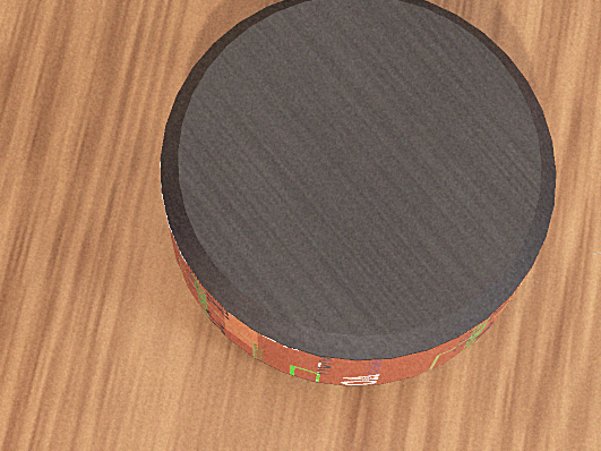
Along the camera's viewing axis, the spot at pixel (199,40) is 32.2 cm out.
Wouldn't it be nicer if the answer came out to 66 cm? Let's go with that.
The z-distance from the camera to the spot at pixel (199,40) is 32.2 cm.
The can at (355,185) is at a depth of 27.4 cm.
